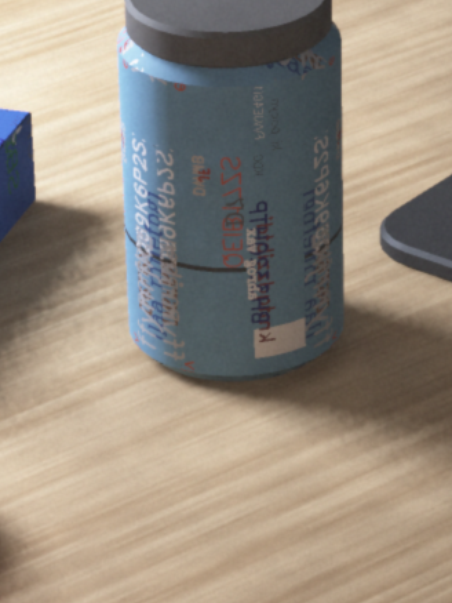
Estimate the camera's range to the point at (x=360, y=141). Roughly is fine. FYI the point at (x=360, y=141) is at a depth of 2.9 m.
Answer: 2.9 m.
